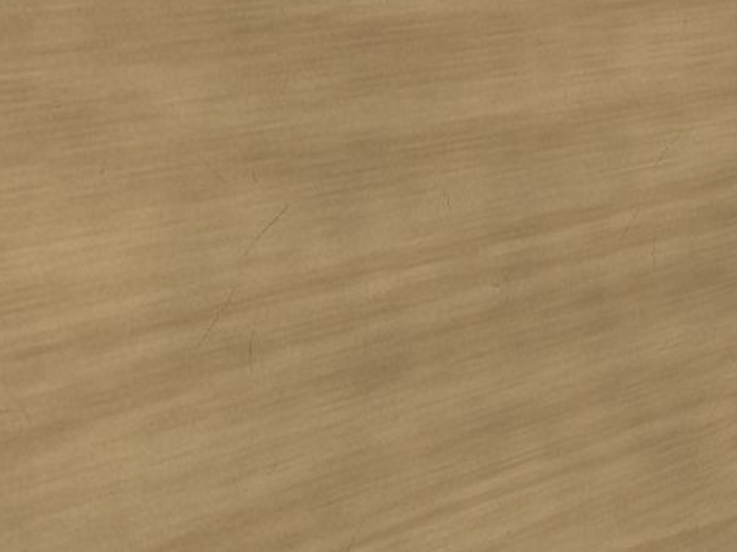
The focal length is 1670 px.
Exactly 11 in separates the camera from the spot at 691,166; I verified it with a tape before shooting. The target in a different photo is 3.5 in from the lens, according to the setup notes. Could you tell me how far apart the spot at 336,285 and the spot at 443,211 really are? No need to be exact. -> Approx. 1 in
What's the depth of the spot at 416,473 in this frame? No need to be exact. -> Approx. 9 in
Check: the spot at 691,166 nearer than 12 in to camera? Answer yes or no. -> Yes
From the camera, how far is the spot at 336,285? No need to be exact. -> Approx. 9 in
